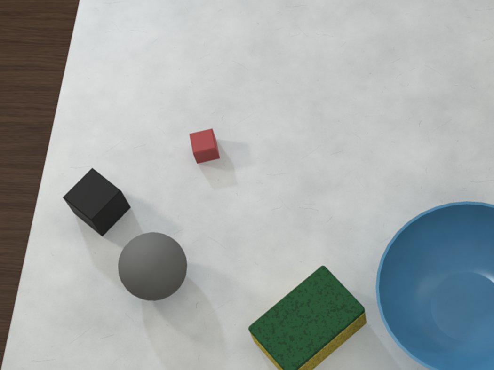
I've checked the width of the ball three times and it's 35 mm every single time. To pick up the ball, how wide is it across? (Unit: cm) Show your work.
True size = 3.5 cm (from the question)
So the width is 3.5 cm.
